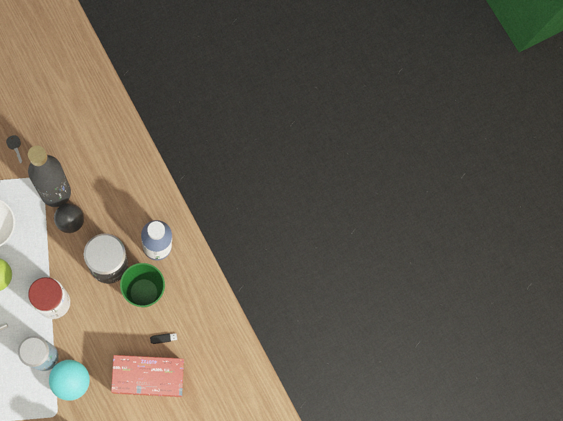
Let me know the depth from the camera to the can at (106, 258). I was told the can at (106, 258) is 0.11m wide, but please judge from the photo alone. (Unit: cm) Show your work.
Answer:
Actual span ≈ 7.1 cm
Edges: (88, 267), (124, 249)
Apparent span = √((124 − 88)² + (267 − 249)²) = 40 px
Focal length ≈ 820 px
Depth = focal length × actual span / apparent span = 820 × 7.1 / 40 = 145.6 cm
